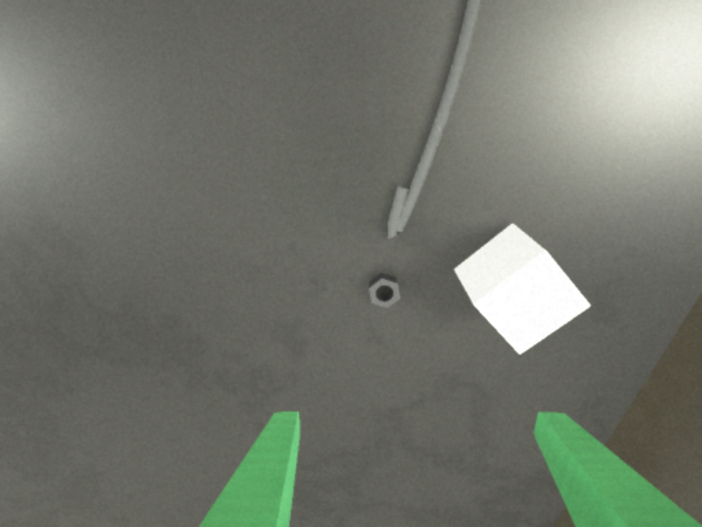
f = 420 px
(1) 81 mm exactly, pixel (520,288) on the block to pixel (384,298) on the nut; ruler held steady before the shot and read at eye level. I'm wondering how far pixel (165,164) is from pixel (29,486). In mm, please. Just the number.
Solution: 293
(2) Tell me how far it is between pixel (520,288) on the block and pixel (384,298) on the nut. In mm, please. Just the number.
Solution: 81
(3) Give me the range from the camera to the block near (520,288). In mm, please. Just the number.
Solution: 210
